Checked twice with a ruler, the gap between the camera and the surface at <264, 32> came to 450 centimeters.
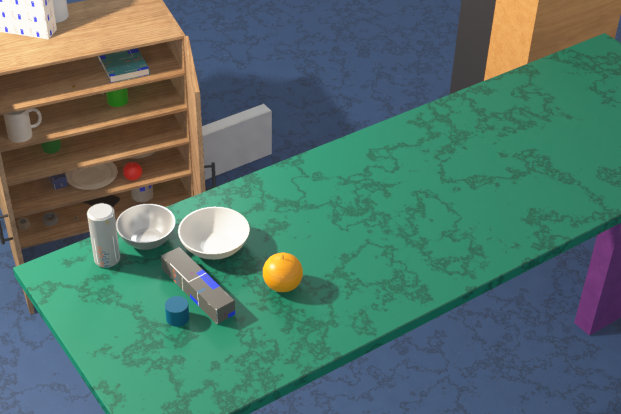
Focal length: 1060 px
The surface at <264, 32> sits 450 centimeters from the camera.
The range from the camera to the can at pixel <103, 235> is 209 centimeters.
